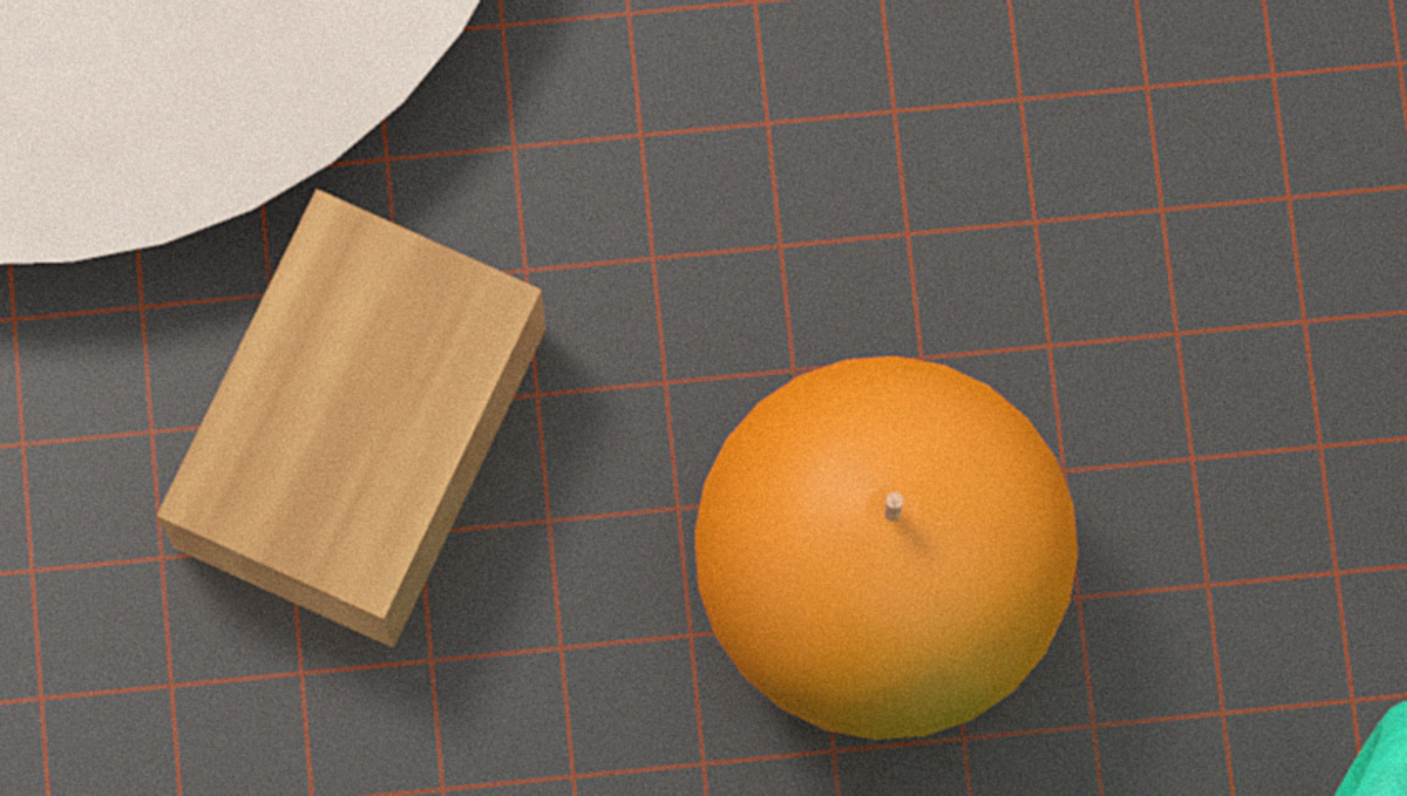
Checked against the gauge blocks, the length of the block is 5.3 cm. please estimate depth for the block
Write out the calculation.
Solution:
Physical size ≈ 5.3 cm, as given
Edge pixels: (270, 591), (436, 244)
Apparent size = √((436 − 270)² + (591 − 244)²) = 385 px
Focal length ≈ 5160 px
Depth = focal length × physical size ÷ apparent size = 5160 × 5.3 ÷ 385 = 71.0 cm
